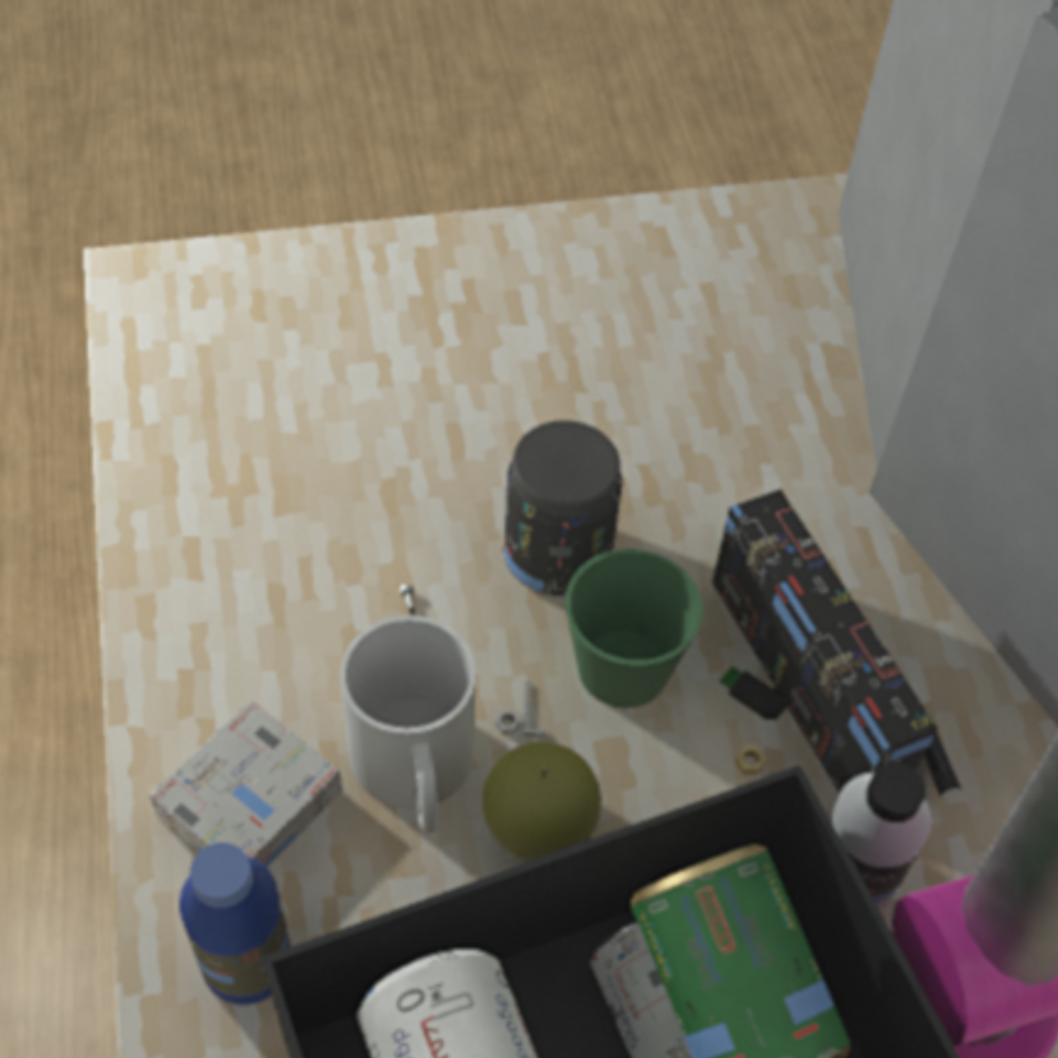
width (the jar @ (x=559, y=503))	2.7 in.
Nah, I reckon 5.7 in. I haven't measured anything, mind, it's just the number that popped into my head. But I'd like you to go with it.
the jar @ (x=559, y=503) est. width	2.7 in.
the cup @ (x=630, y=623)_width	3.2 in.
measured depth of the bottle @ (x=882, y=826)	34.9 in.
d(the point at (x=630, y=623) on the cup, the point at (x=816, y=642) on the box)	5.4 in.
